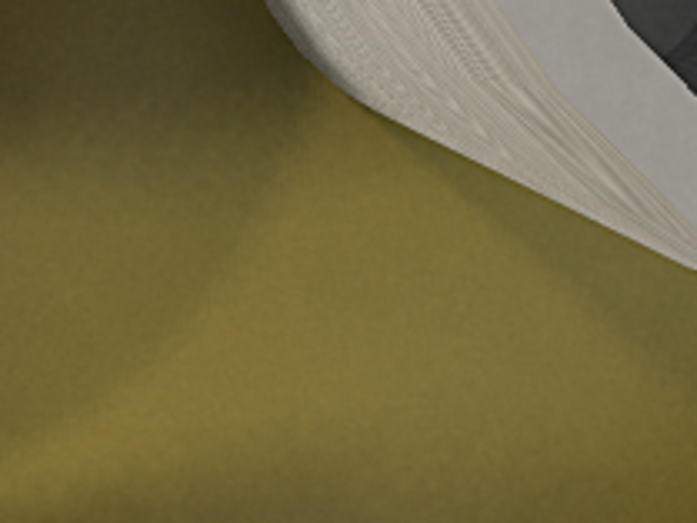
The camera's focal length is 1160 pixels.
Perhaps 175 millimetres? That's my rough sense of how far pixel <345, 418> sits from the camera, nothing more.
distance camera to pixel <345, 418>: 137 millimetres
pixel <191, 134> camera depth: 129 millimetres
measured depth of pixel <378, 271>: 136 millimetres
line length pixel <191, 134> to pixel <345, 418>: 38 millimetres
